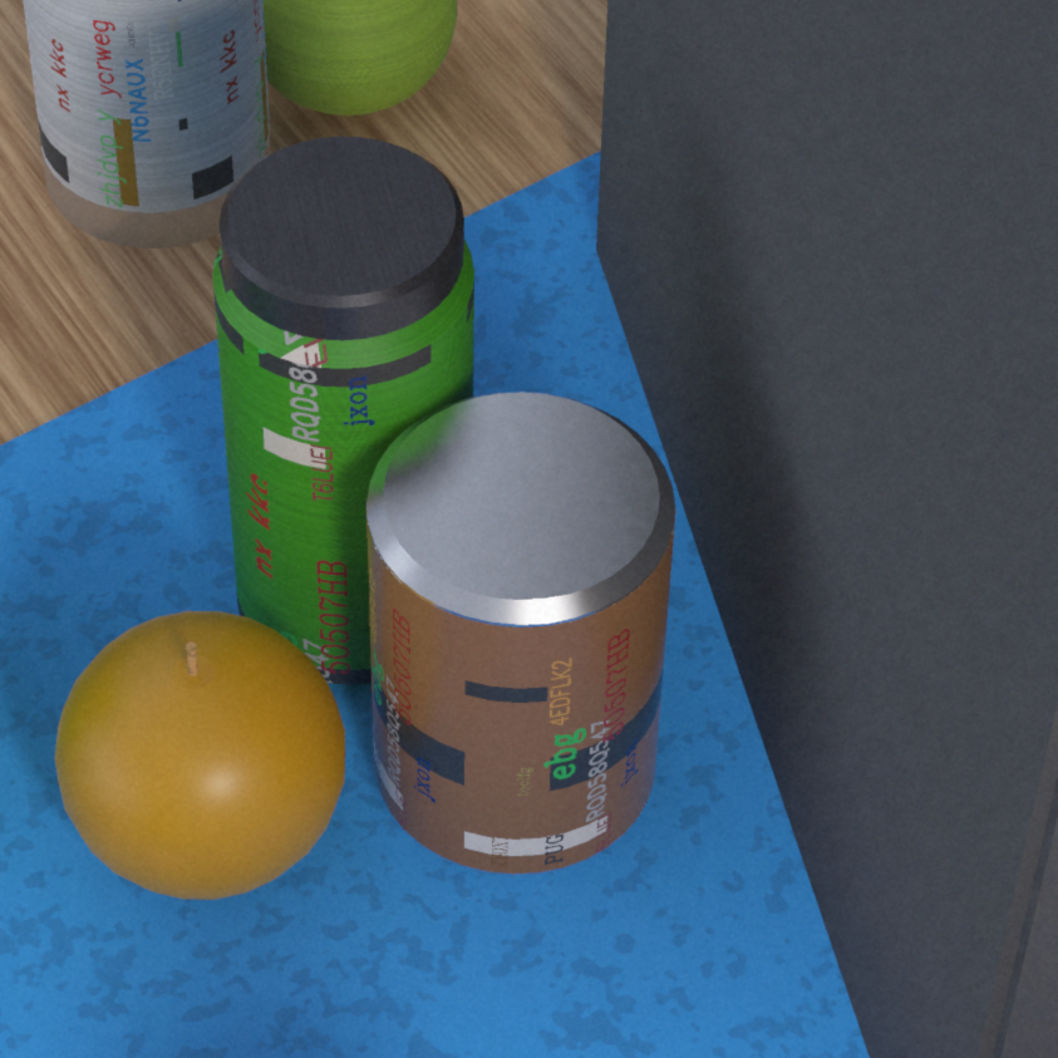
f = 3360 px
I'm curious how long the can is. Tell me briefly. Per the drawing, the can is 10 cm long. The span of the can along its longest direction is 10 cm.
